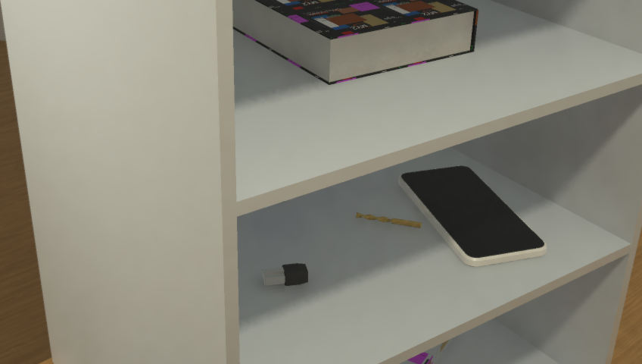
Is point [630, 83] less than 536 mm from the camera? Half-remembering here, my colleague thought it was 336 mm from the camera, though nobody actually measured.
No
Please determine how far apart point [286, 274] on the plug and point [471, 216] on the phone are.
It's about 176 mm.
